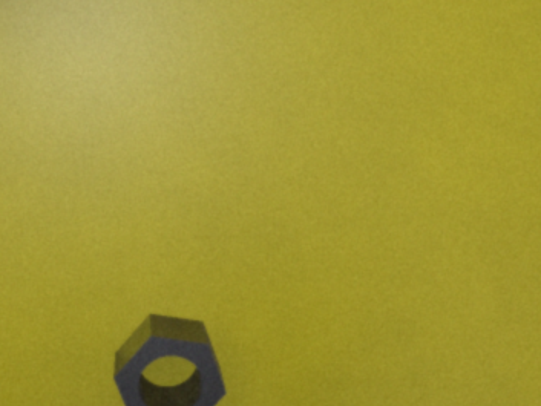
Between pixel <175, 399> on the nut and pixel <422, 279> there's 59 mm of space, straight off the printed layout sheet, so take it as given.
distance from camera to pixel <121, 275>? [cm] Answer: 13.6
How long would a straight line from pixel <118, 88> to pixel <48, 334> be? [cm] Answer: 5.4
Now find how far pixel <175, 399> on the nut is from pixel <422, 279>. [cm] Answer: 5.9
